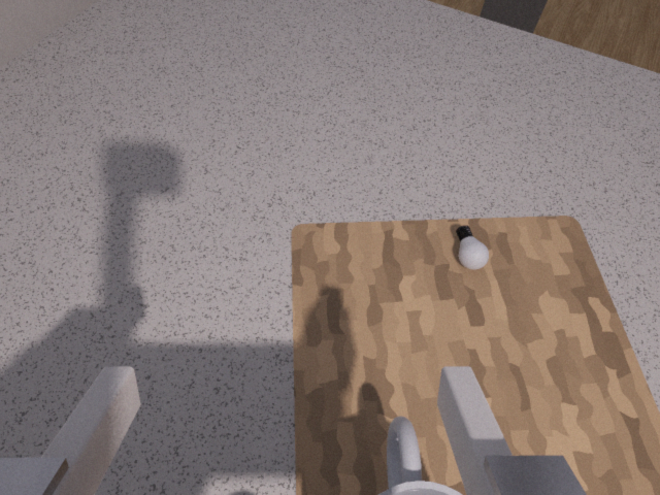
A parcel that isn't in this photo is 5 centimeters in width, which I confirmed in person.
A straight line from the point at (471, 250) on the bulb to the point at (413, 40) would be 31 centimeters long.
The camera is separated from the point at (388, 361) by 34 centimeters.
